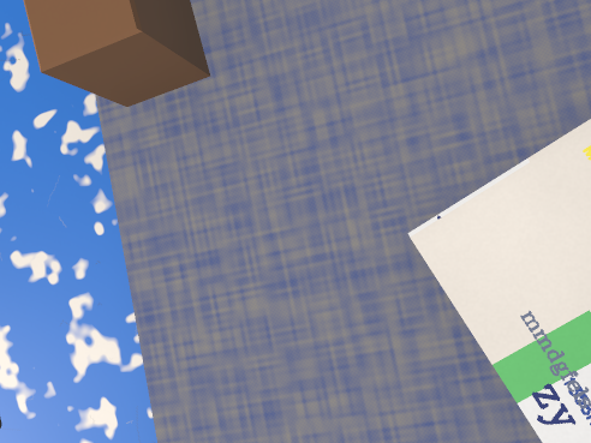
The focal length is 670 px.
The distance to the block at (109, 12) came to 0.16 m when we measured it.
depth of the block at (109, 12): 0.16 m.
